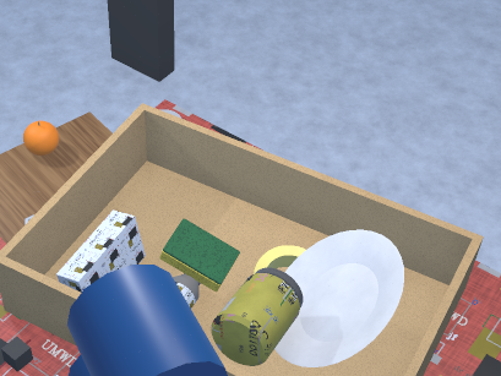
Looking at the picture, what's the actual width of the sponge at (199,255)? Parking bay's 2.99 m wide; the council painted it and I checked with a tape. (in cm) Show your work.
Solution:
Depth ~ 140.1 cm
Endpoints: (171, 237), (228, 272)
Span in the image = sqrt((228 - 171)**2 + (272 - 237)**2) = 67 px
Focal length ~ 930 px
True span = depth * span in the image / focal length = 140.1 * 67 / 930 = 10.1 cm
